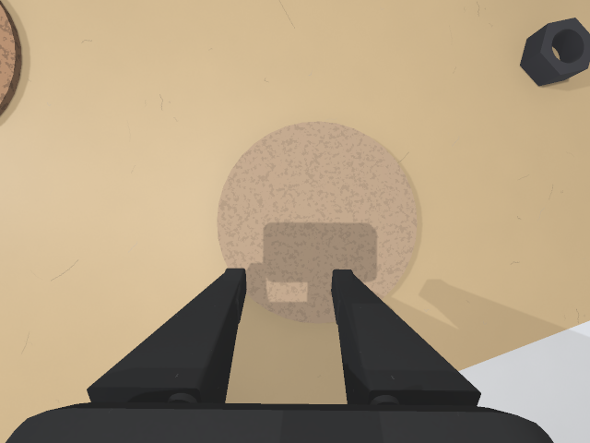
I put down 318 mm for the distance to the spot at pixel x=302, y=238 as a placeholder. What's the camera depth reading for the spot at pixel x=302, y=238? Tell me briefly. The spot at pixel x=302, y=238 has a depth from the camera of 161 mm.
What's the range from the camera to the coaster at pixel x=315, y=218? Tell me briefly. Along the camera's viewing axis, the coaster at pixel x=315, y=218 is 161 mm out.
